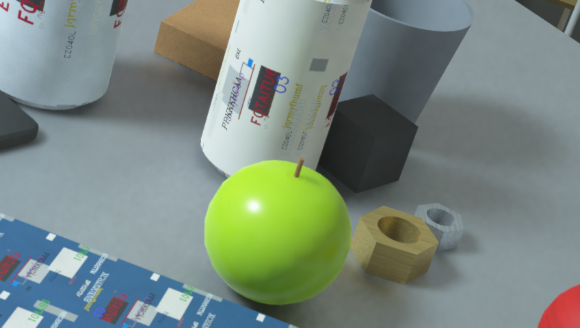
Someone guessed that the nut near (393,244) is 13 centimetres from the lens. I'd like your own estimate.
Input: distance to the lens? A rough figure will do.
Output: Somewhere near 75 centimetres.
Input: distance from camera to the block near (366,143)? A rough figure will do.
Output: 81 centimetres from the camera.
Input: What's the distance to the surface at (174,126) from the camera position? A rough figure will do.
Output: Looks like 83 centimetres.
